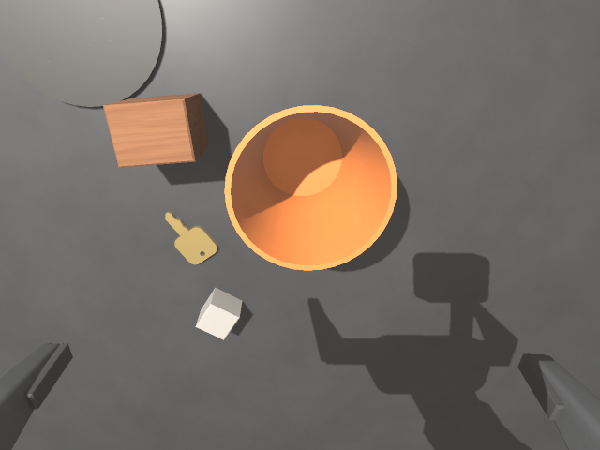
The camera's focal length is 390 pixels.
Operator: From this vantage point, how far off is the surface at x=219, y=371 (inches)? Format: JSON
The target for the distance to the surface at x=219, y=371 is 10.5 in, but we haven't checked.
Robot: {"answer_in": 13.8}
